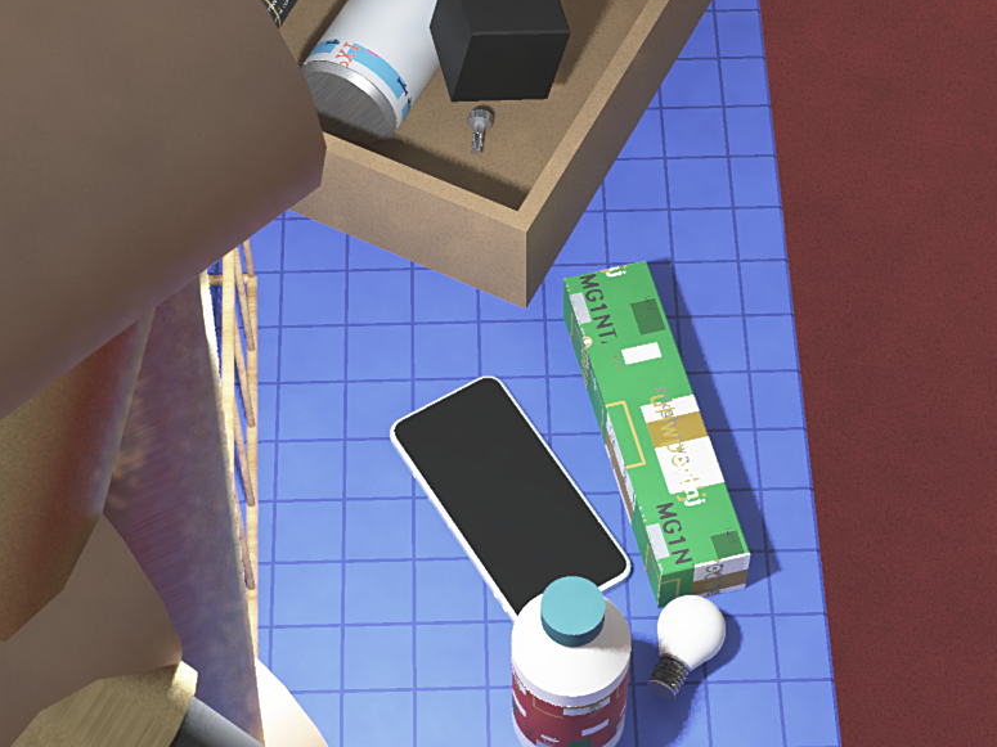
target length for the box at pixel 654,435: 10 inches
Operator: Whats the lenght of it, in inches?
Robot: 7 inches
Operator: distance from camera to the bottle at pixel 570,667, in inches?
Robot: 45 inches
